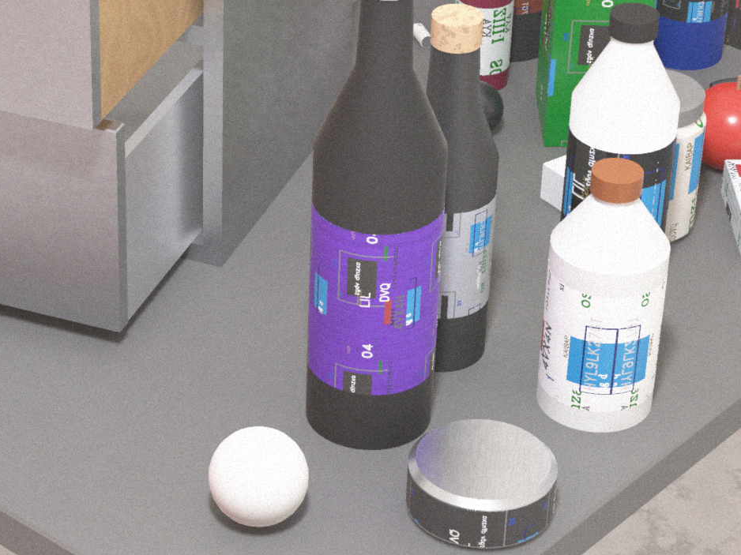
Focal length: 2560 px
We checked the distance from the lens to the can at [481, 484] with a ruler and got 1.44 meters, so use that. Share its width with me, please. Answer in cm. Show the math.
Depth = 144.0 cm, as given
Edge pixels: (407, 480), (555, 488)
Size in the image = sqrt((555 - 407)^2 + (488 - 480)^2) = 148 px
True size = depth * size in the image / focal length = 144.0 * 148 / 2560 = 8.3 cm
